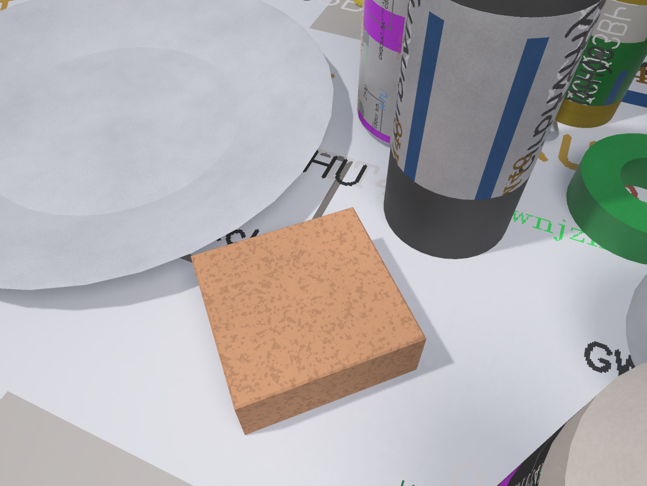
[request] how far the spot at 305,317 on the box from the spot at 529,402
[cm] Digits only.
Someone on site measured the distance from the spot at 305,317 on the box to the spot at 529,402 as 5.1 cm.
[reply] 5.1
